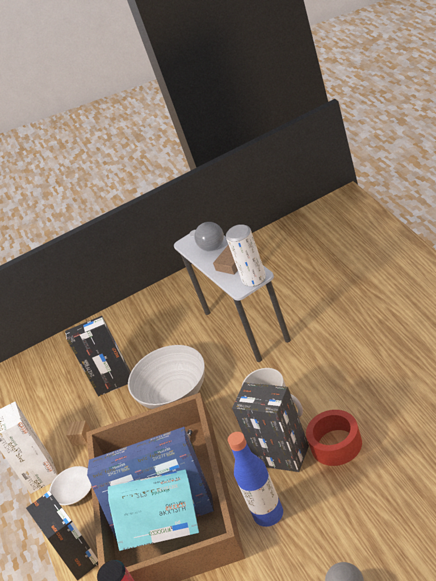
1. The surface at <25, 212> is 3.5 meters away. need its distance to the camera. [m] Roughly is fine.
3.5 meters
